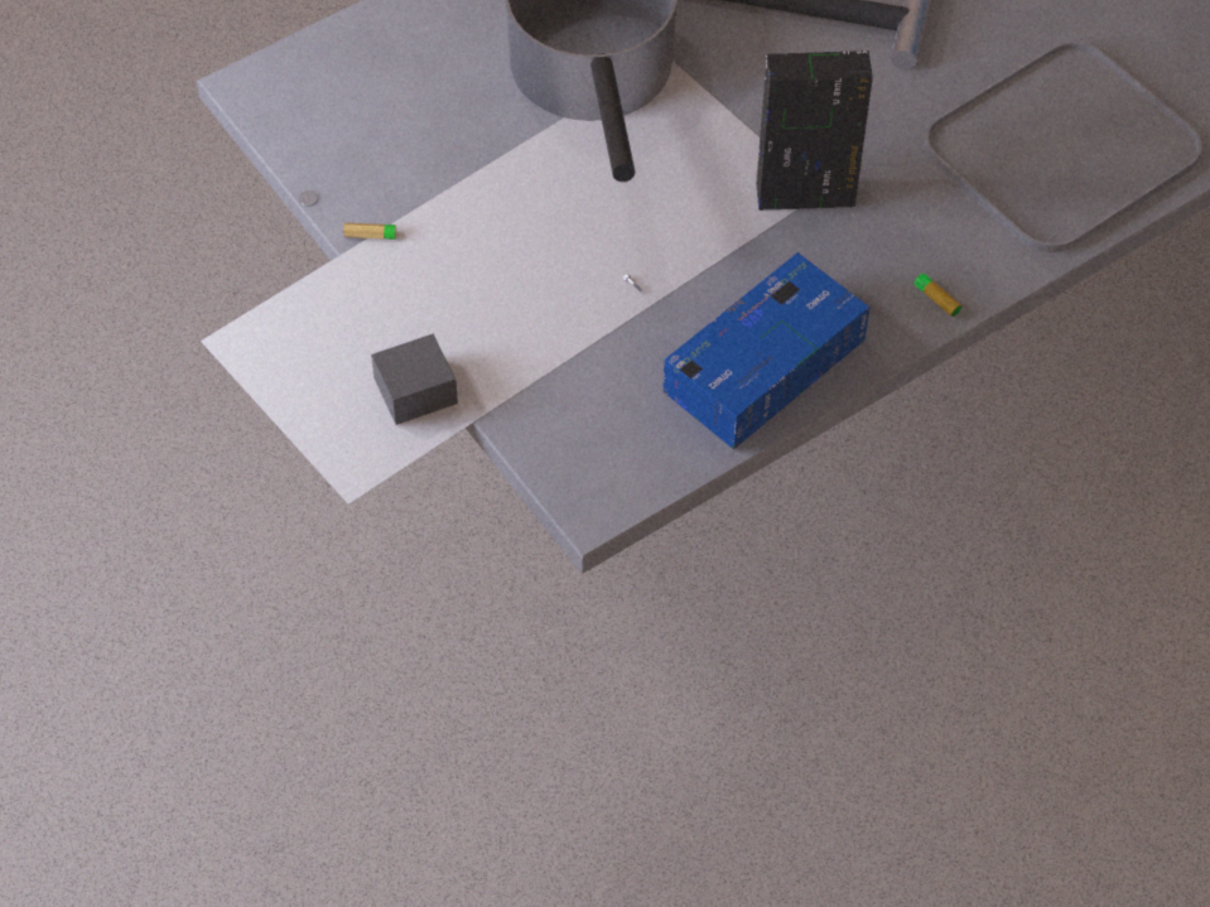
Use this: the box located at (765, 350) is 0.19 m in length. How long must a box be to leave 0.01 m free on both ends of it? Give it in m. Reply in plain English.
Going by the figure you gave, it's 0.21 m.

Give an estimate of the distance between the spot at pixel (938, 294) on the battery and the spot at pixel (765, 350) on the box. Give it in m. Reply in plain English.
It comes to 0.2 m.

